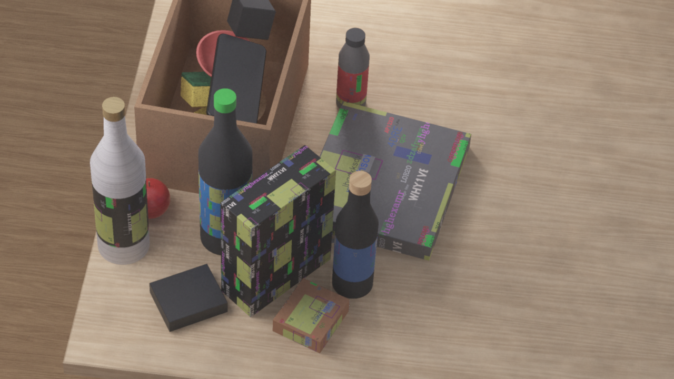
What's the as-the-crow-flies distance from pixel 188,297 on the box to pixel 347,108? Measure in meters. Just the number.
0.4

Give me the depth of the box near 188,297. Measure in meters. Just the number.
2.6

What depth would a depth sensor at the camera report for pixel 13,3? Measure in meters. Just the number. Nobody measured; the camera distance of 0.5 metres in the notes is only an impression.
4

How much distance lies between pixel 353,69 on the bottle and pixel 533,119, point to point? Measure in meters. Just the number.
0.3

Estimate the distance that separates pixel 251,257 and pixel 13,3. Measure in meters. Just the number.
1.7

